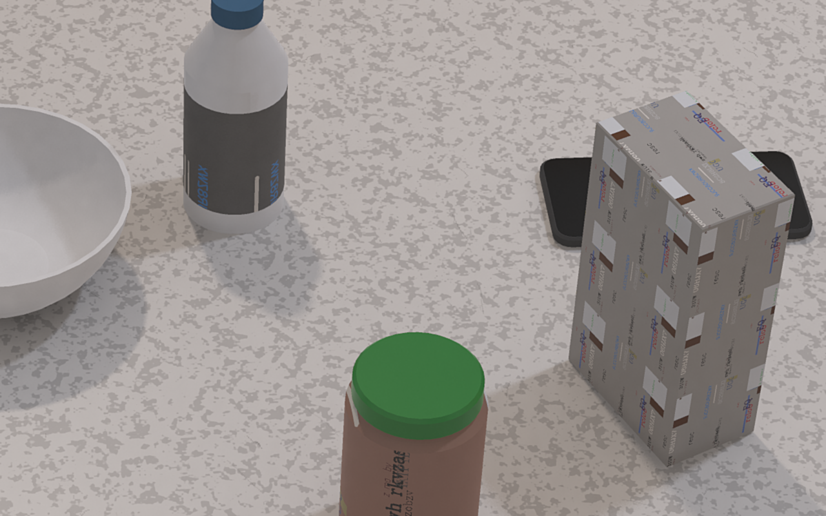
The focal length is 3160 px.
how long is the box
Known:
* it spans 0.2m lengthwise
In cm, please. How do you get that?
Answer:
True span = 20.0 cm, as given
No estimate is needed, so the answer is 20.0 cm.
